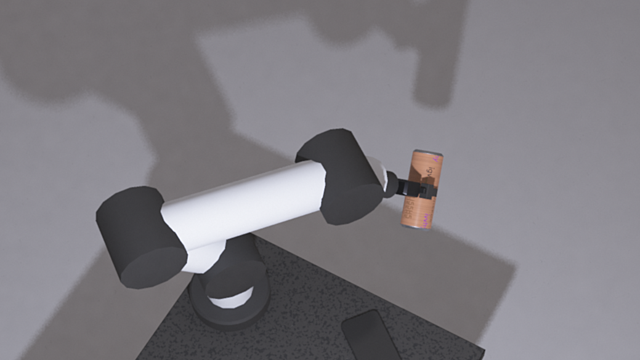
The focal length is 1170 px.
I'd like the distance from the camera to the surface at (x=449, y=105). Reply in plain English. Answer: The range from the camera to the surface at (x=449, y=105) is 2.96 meters.
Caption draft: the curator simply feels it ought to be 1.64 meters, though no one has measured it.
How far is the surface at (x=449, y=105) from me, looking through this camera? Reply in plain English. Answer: The camera sees the surface at (x=449, y=105) at a depth of 2.96 meters.
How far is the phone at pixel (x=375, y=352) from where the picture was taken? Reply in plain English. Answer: The scene depth at the phone at pixel (x=375, y=352) is 1.93 meters.
